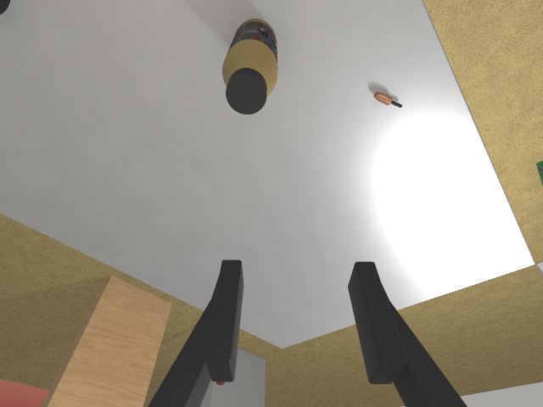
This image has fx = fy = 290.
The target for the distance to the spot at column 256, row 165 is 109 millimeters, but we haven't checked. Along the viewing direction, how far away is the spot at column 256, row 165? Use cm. 42.9 cm
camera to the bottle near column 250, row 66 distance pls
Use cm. 21.5 cm
